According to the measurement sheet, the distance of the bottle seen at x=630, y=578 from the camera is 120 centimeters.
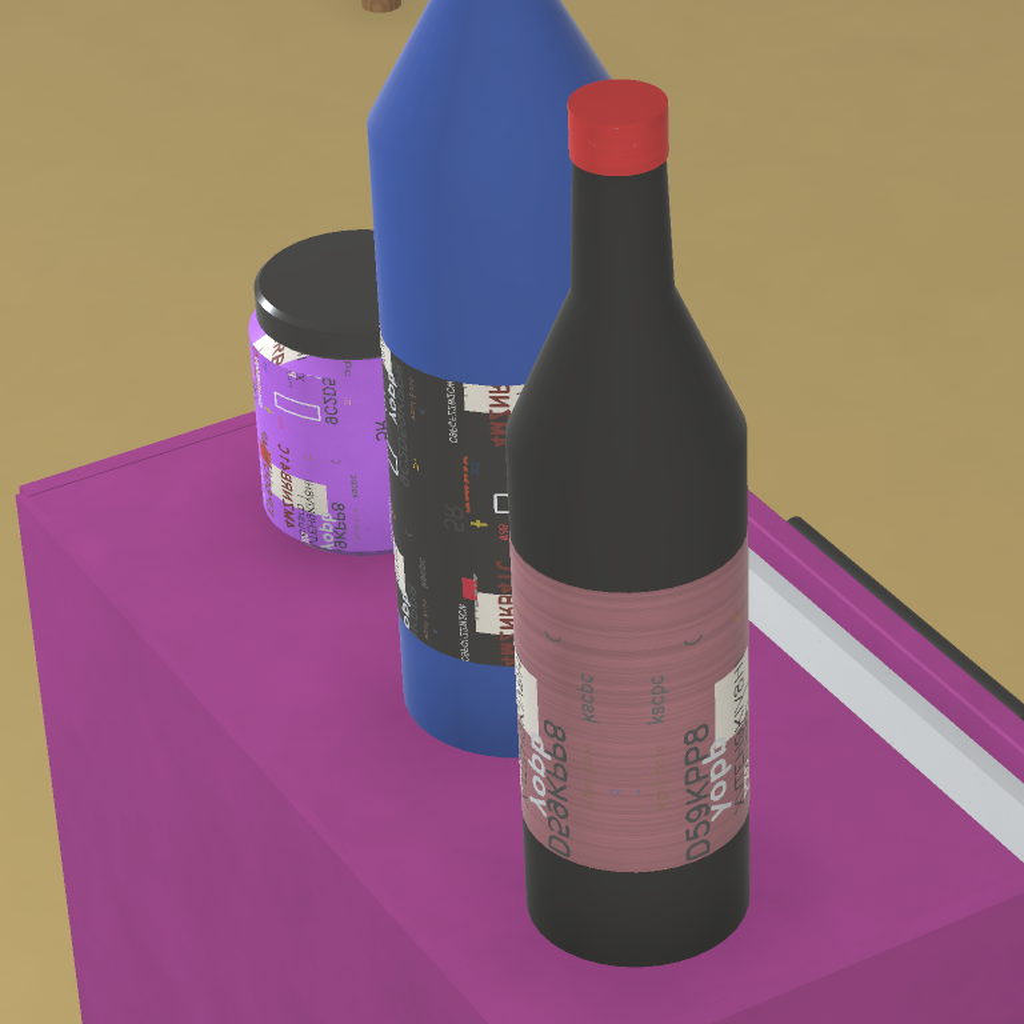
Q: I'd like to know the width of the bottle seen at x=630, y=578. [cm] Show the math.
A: Distance ≈ 120.0 cm, as given
Edge pixels: (510, 524), (747, 522)
Size in pixels = √((747 − 510)² + (524 − 522)²) = 237 px
Focal length ≈ 3940 px
Real size = distance × size in pixels / focal length = 120.0 × 237 / 3940 = 7.2 cm
